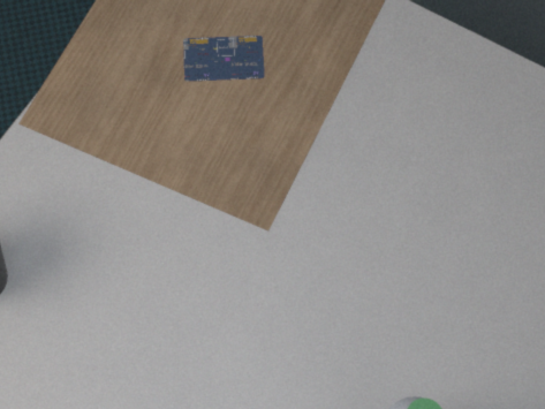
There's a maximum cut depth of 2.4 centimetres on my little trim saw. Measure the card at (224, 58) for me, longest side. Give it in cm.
It measures roughly 8.4 centimetres.

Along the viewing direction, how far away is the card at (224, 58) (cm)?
110.5 centimetres.

